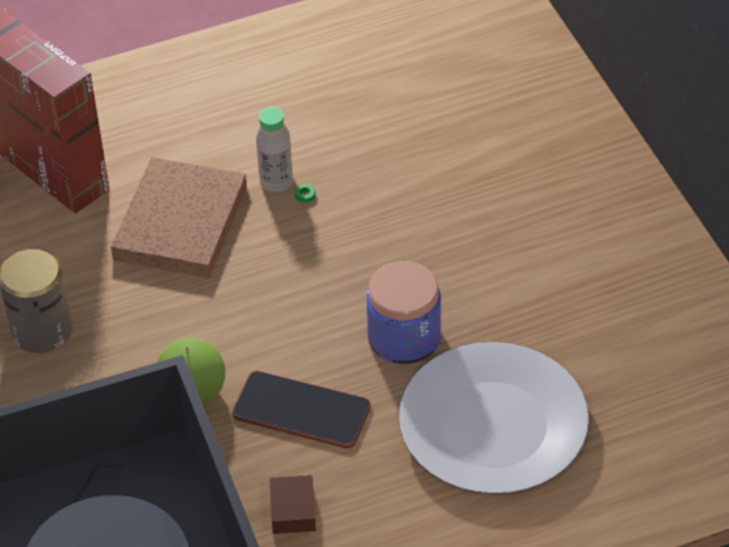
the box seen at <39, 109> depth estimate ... 2.66 m
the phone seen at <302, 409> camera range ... 2.54 m
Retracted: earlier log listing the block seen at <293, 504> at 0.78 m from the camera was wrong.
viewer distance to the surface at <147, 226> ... 2.71 m
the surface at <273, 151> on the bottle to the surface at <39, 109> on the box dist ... 0.29 m
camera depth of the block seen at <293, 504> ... 2.44 m
